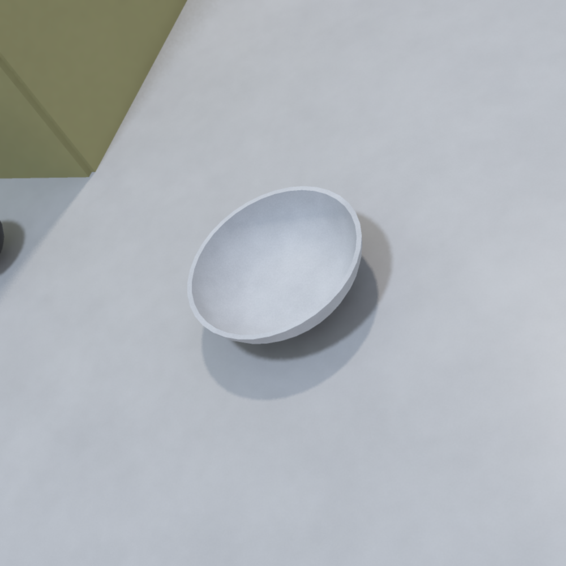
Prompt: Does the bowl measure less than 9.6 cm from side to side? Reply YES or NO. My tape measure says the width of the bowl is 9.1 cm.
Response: YES

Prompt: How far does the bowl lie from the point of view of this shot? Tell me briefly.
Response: The depth is 59.4 cm.

